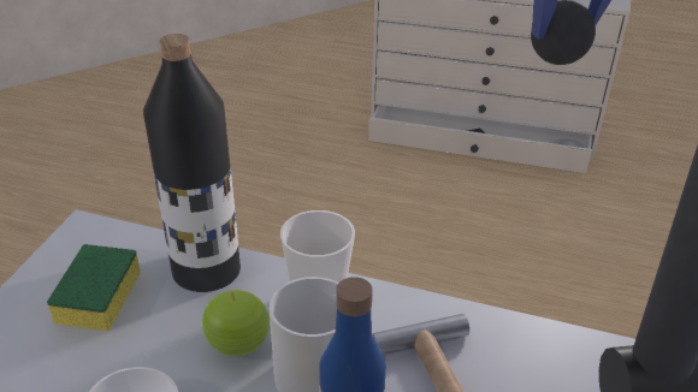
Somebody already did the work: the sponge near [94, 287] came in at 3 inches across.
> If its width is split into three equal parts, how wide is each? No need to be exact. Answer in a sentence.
That would be 1 inch.
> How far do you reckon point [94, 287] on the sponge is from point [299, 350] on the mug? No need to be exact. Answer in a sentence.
It comes to 11 inches.
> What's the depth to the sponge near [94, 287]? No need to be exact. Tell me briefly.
37 inches.
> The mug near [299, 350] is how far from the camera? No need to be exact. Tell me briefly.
31 inches.
